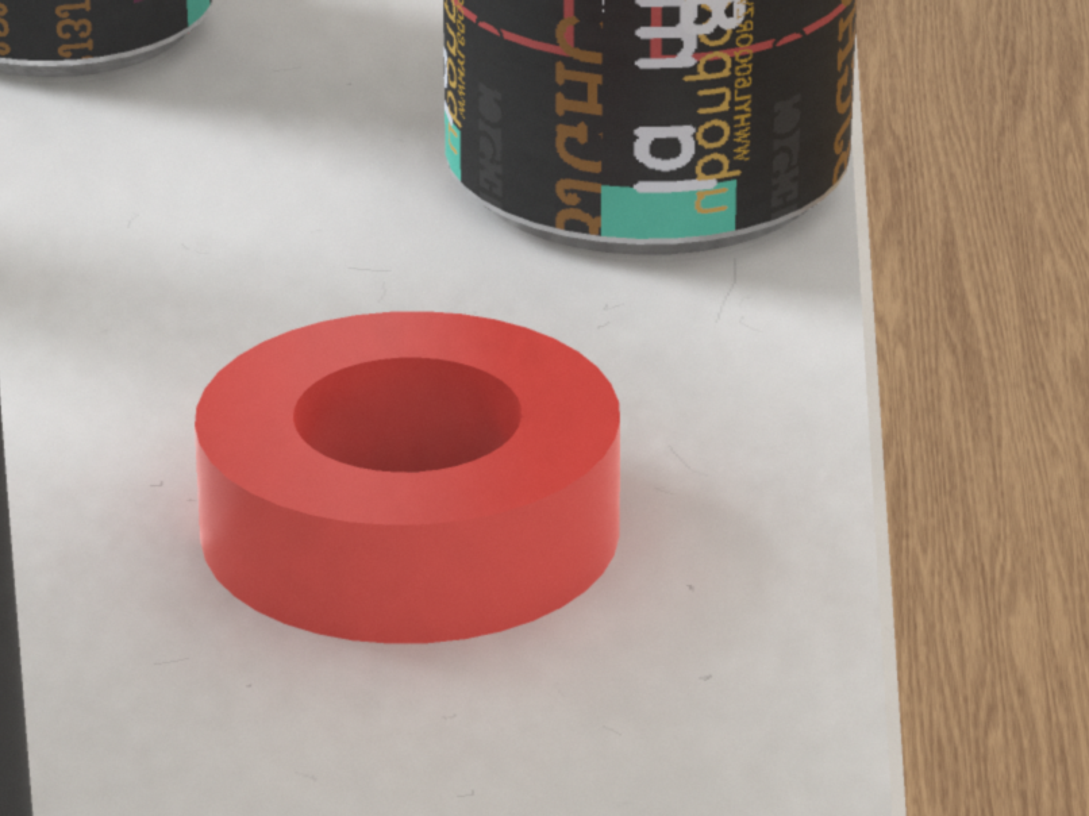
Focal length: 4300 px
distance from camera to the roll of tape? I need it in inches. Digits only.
22.7
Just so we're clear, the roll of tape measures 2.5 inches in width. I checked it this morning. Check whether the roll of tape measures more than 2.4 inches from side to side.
yes
